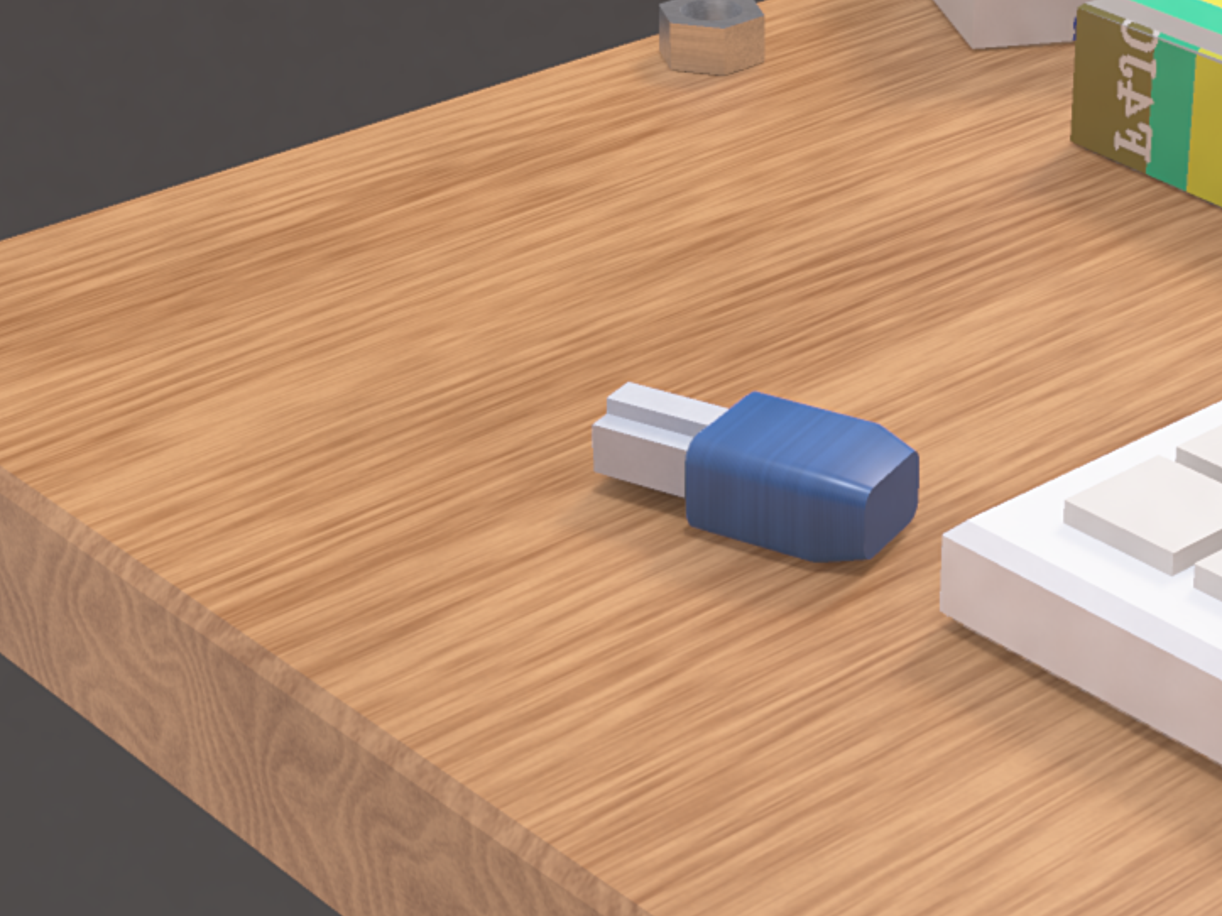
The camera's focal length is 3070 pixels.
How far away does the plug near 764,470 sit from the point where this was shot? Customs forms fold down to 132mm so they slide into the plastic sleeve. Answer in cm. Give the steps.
True size: about 4.1 cm
Endpoints: (592, 425), (915, 511)
Size in the image = sqrt((915 - 592)^2 + (511 - 425)^2) = 334 px
Distance = focal length * true size / size in the image = 3070 * 4.1 / 334 = 37.7 cm
